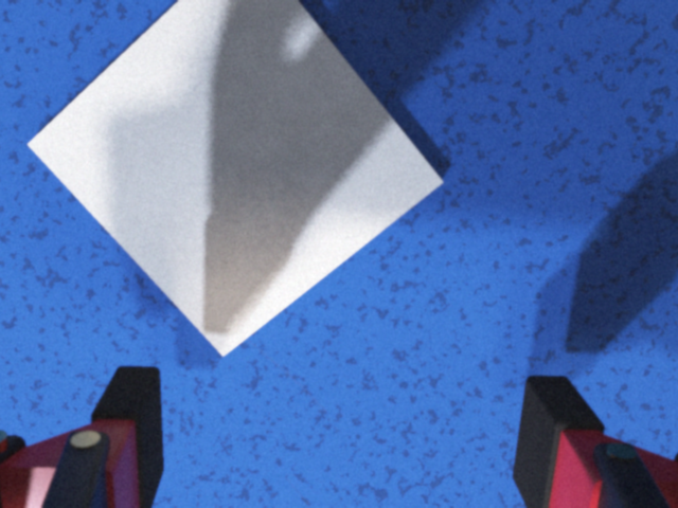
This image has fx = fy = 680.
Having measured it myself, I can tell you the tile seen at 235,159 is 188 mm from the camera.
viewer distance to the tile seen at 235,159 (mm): 188
